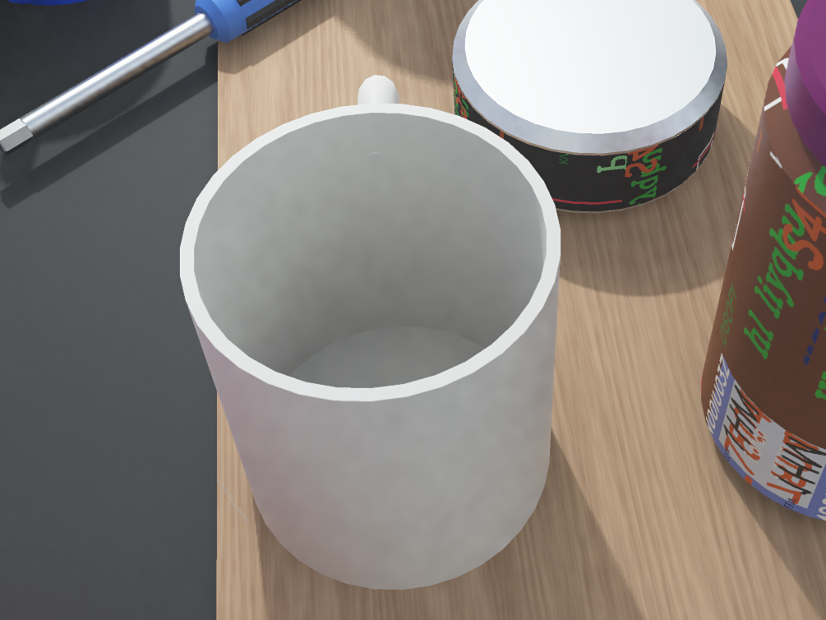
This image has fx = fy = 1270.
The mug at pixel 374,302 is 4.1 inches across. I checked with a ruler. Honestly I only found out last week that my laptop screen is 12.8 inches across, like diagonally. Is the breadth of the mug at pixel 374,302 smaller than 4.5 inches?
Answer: yes
